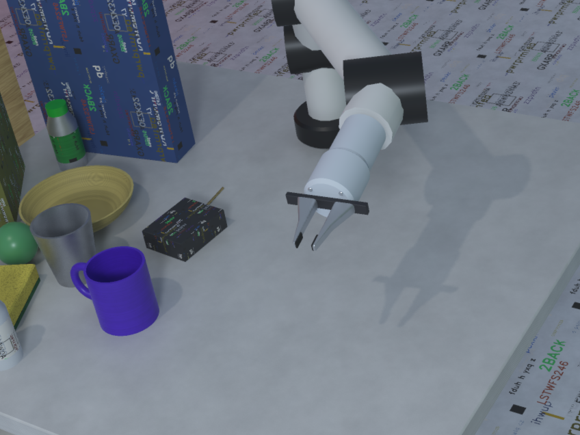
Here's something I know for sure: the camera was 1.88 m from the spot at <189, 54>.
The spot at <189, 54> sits 1.88 m from the camera.
